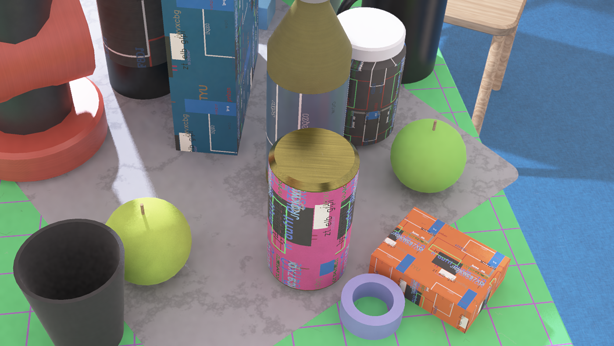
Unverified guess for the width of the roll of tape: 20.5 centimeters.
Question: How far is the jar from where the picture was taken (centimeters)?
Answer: Depth: 68.2 centimeters.

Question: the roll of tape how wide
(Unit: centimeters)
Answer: About 4.8 centimeters.

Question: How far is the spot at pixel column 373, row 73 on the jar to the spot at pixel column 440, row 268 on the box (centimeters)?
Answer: Estimated: 18.2 centimeters.

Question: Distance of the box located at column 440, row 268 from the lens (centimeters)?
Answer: 61.3 centimeters from the camera.

